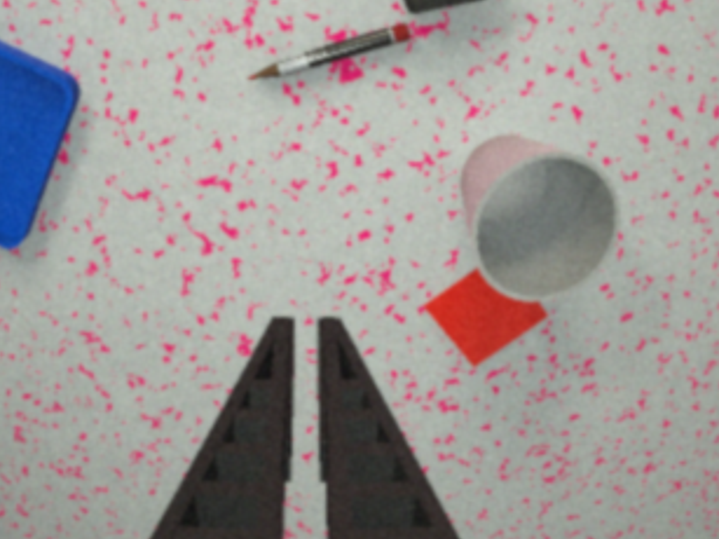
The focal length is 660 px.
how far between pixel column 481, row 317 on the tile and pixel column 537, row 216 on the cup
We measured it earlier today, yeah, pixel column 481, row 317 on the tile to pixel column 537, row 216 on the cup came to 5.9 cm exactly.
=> 5.9 cm.
